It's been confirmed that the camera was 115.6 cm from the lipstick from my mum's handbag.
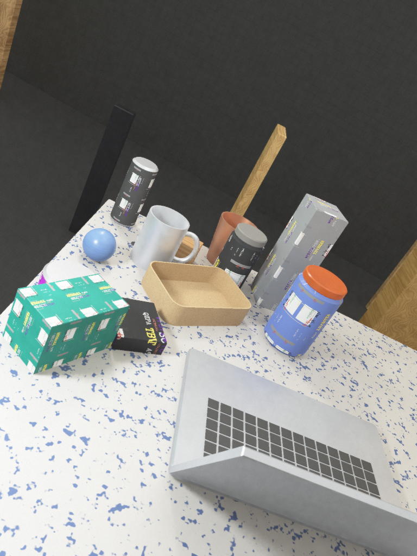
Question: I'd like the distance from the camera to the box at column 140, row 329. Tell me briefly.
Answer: Estimated at 71.3 cm.

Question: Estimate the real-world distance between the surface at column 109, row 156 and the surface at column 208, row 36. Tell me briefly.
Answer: That's roughly 188 cm.

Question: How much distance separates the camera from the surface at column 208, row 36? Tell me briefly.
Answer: Roughly 370.2 cm.

